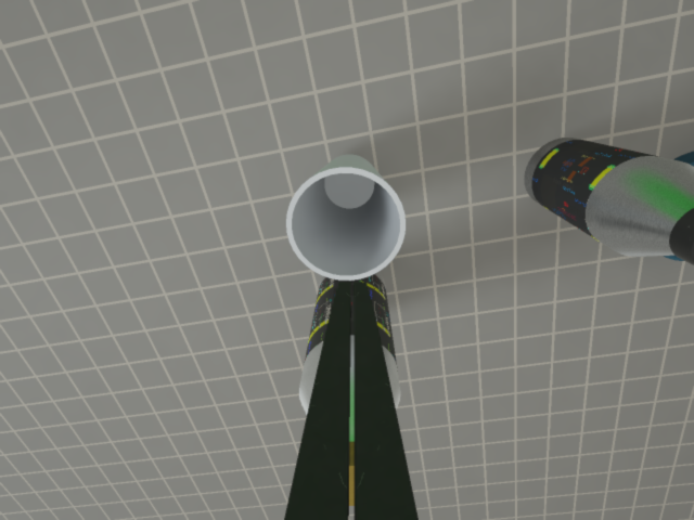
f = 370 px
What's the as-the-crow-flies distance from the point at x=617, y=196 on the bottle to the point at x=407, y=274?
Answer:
17.6 centimetres
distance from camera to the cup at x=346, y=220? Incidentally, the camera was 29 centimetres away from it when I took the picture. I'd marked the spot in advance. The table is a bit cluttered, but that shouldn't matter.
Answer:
29 centimetres
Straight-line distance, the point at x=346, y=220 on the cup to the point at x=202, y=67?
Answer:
15.5 centimetres
